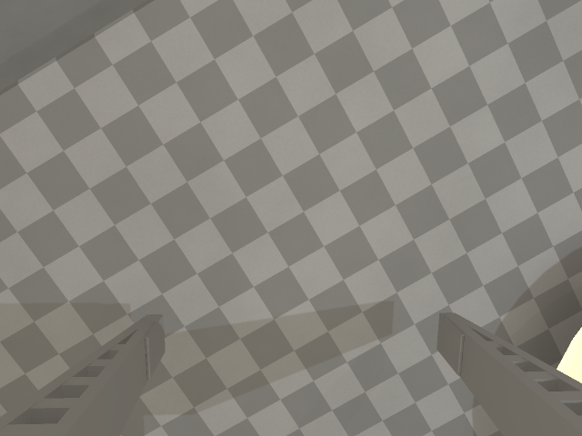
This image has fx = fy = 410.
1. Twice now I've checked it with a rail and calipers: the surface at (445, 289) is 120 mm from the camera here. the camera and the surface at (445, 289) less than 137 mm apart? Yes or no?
yes
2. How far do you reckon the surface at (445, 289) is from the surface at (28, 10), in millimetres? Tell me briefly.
The straight-line distance between the surface at (445, 289) and the surface at (28, 10) is 333 mm.
